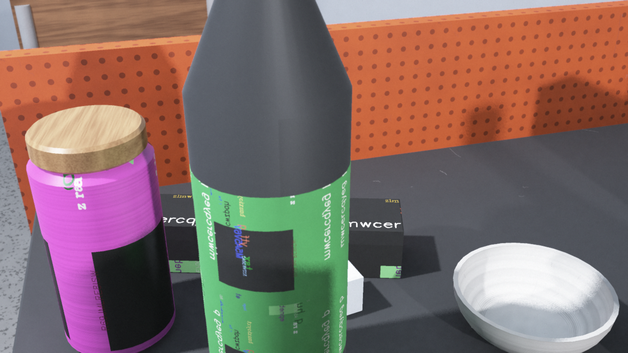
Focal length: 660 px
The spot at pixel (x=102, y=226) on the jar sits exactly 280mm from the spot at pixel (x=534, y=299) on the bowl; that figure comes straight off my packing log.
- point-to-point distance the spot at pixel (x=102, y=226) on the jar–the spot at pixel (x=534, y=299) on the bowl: 280mm
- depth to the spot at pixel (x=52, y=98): 525mm
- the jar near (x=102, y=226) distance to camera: 349mm
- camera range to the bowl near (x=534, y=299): 438mm
